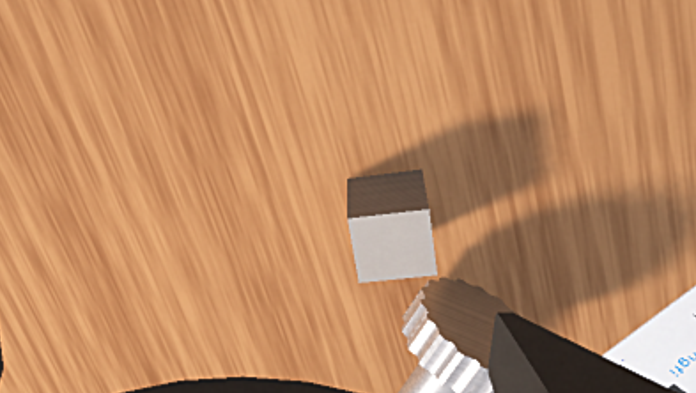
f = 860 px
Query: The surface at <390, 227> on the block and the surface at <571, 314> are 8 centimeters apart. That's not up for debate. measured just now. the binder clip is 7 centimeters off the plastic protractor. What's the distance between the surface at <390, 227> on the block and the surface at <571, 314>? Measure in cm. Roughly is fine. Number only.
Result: 8
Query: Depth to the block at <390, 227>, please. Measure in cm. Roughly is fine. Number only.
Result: 25
